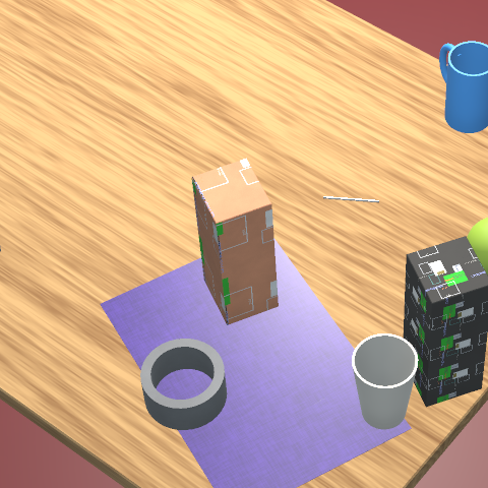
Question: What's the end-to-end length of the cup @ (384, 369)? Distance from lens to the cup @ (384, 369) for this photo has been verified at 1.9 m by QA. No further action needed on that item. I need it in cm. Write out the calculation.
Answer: Depth: about 190.0 cm (as stated)
Opposite edges: (384, 333), (384, 428)
Size in pixels = 428 - 333 = 95 px
Focal length: about 1650 px
Actual size = depth * size in pixels / focal length = 190.0 * 95 / 1650 = 10.9 cm
